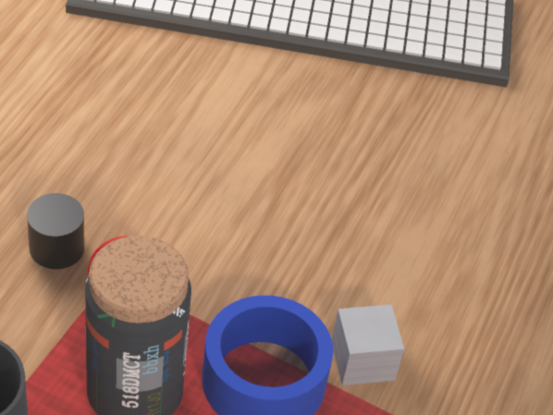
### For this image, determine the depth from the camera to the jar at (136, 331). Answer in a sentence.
The jar at (136, 331) sits 95.5 cm from the camera.

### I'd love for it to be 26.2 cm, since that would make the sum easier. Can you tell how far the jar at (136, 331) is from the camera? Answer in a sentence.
The z-distance from the camera to the jar at (136, 331) is 95.5 cm.

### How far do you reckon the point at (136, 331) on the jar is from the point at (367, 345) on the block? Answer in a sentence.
The straight-line distance between the point at (136, 331) on the jar and the point at (367, 345) on the block is 21 cm.

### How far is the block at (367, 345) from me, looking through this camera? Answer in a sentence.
The depth at the block at (367, 345) is 107.9 cm.

